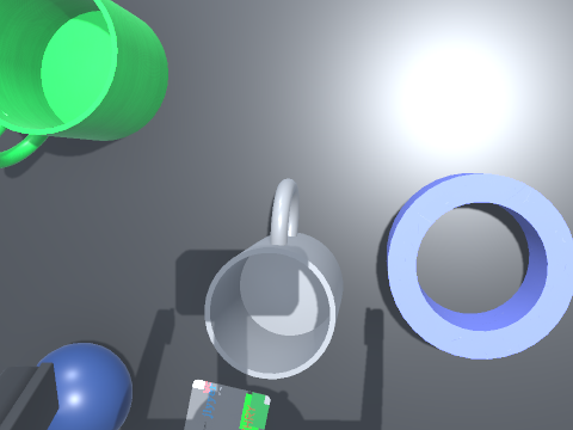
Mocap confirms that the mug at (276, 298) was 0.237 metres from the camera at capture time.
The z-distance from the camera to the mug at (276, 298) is 0.237 metres.
